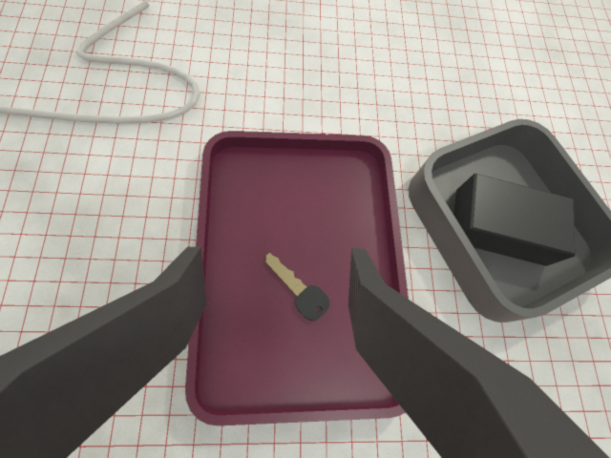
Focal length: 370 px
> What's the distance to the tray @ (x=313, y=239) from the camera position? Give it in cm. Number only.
25.2
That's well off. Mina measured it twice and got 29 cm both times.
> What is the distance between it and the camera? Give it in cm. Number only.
29
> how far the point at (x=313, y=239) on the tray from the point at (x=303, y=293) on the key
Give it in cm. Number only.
4.4
